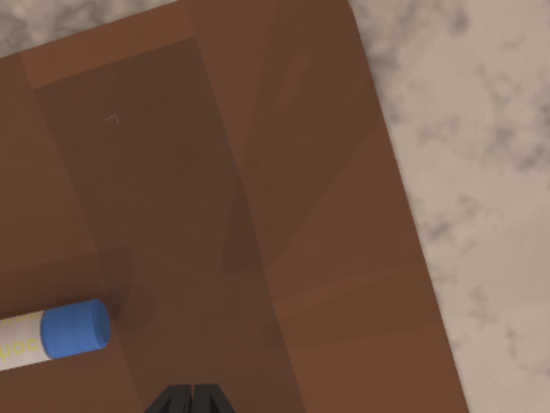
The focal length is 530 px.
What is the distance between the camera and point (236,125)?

136 mm

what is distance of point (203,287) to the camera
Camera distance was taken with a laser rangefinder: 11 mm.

Roughly 143 mm. The 11 mm figure must have the wrong number or unit.

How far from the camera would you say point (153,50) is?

130 mm

